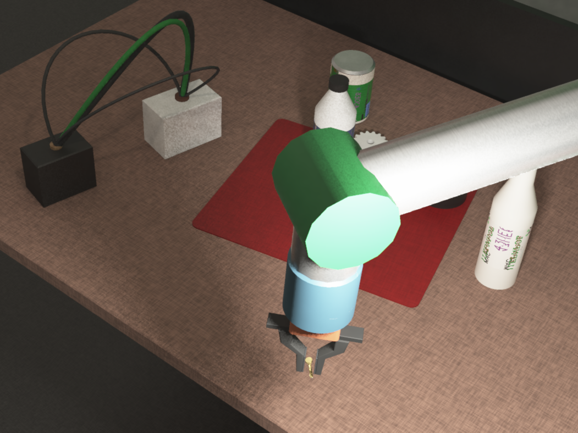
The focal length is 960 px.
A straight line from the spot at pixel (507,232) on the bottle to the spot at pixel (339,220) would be 612 millimetres long.
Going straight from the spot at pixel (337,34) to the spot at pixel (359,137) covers 362 millimetres.
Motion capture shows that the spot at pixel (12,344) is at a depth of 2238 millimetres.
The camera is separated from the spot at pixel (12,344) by 2238 millimetres.
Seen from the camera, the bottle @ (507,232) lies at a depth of 1319 millimetres.
